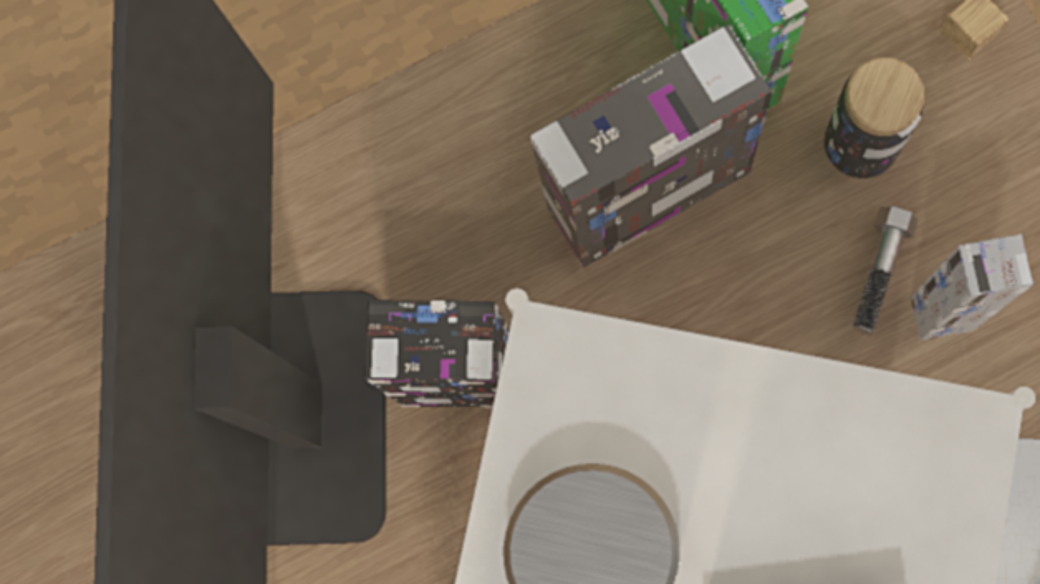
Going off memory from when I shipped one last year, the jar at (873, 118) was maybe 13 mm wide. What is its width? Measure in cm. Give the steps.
Depth ≈ 114.3 cm
Edge pixels: (838, 100), (908, 135)
Size in pixels = √((908 - 838)² + (135 - 100)²) = 78 px
Focal length ≈ 1410 px
Real size = depth · size in pixels / focal length = 114.3 · 78 / 1410 = 6.3 cm
